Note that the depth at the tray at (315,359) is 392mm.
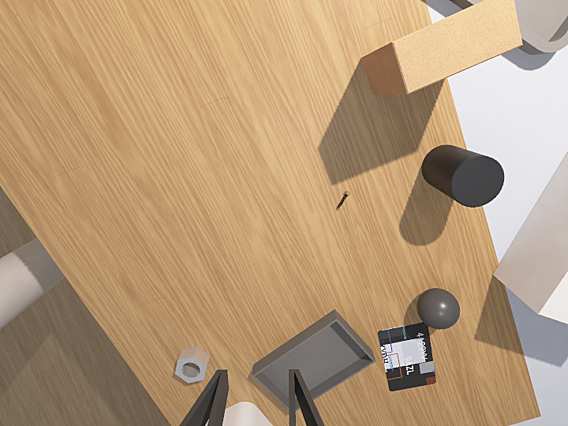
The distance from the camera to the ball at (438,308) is 332mm.
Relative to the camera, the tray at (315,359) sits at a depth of 392mm.
